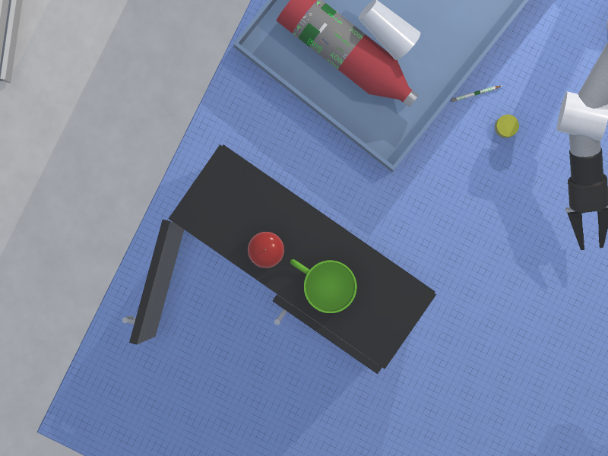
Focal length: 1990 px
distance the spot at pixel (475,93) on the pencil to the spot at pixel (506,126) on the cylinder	0.1m
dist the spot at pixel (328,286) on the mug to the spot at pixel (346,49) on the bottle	0.58m
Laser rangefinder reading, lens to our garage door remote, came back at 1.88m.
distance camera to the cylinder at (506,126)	3.91m
